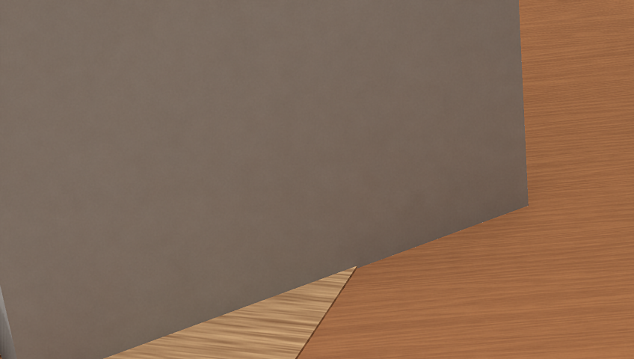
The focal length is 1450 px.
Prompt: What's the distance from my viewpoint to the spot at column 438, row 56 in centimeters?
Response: Roughly 75.4 cm.

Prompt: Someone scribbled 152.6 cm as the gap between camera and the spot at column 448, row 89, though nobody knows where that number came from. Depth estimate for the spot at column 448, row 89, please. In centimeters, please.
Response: Roughly 76.4 cm.

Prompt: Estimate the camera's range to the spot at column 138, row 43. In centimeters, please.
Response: Roughly 66.8 cm.

